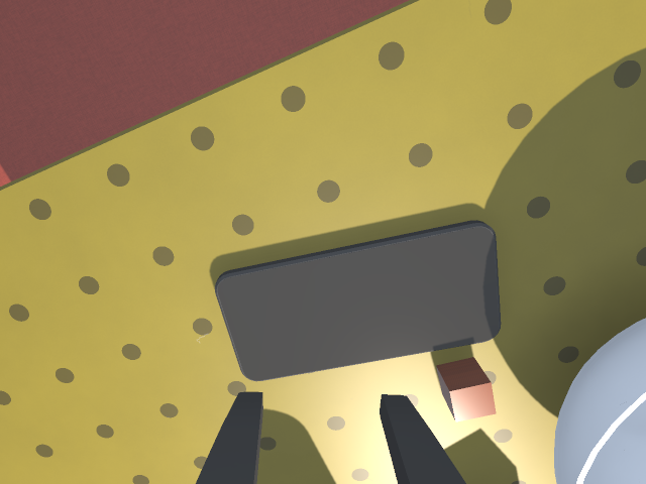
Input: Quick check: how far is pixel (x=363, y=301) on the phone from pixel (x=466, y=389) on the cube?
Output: About 7.9 cm.
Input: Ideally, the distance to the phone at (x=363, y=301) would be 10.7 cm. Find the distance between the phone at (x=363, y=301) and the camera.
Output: About 23.6 cm.
